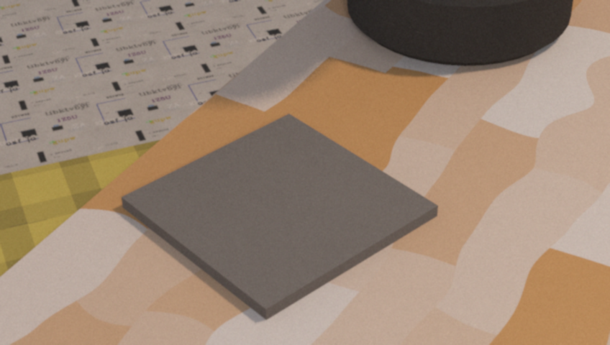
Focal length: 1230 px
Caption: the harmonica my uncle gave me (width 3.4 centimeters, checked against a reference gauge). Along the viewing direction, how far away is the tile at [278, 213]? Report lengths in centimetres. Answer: It's roughly 44.4 centimeters from the lens.
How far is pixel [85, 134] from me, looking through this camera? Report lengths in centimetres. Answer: 196.3 centimeters or so.
